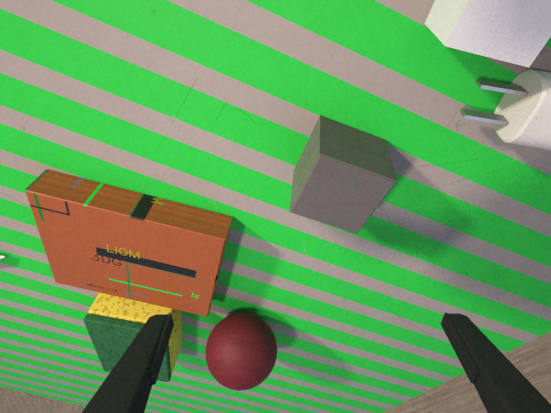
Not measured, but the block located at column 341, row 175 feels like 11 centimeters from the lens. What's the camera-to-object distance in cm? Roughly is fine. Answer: 14
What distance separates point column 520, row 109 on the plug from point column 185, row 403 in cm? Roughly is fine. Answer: 49
